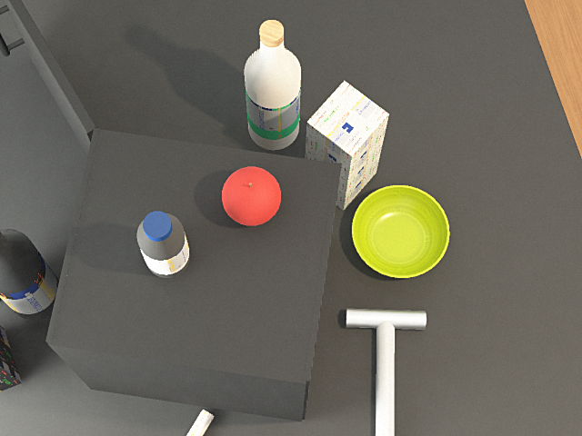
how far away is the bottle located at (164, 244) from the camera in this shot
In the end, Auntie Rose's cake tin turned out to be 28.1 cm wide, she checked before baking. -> 119.5 cm
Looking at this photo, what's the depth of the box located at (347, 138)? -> 142.8 cm
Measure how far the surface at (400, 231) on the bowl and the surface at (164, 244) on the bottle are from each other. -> 50.9 cm
